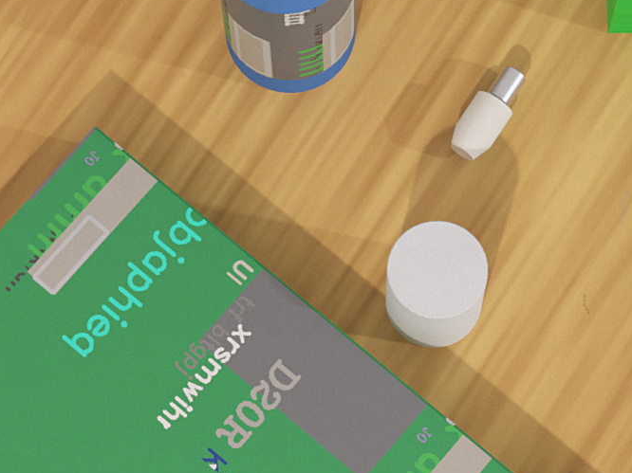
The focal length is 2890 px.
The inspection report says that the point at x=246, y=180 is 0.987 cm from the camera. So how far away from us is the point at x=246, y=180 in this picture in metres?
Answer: Roughly 0.987 m. The 0.987 cm figure must have the wrong number or unit.
